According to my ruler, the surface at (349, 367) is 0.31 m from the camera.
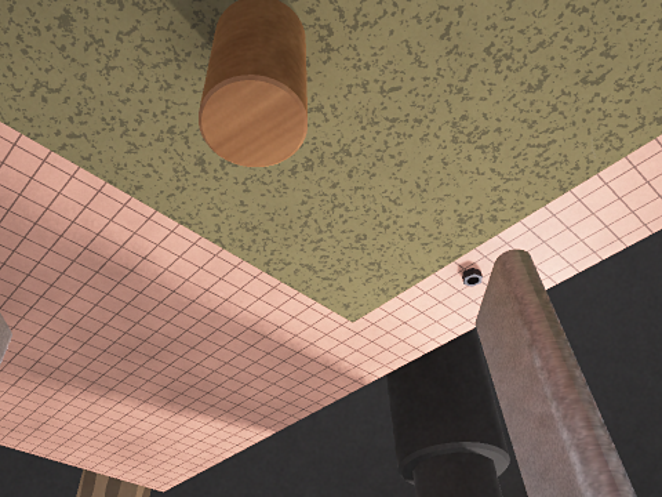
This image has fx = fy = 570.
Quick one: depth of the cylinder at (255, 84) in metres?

roughly 0.134 m

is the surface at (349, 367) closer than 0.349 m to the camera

yes

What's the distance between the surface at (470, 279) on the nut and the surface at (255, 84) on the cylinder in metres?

roughly 0.156 m

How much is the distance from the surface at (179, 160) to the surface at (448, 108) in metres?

roughly 0.095 m

